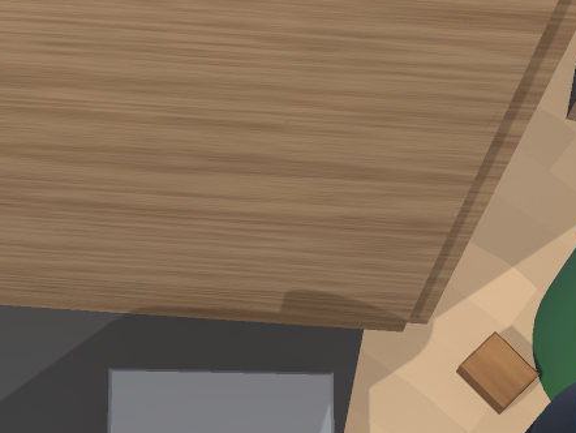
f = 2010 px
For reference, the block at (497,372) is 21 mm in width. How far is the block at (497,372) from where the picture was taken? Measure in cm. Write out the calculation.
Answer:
True span ≈ 2.1 cm (as stated)
Endpoints: (475, 351), (519, 394)
Span in the image = √((519 − 475)² + (394 − 351)²) = 62 px
Distance from the camera = focal length × true span ÷ span in the image = 2010 × 2.1 ÷ 62 = 68.1 cm
